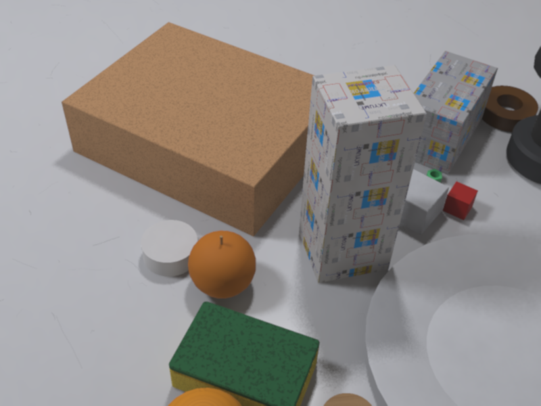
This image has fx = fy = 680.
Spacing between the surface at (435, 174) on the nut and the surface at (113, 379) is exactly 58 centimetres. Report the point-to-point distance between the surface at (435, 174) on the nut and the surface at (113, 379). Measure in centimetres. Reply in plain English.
The stated value is 58 centimetres.

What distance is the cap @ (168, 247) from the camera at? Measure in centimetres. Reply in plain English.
It's 92.4 centimetres away.

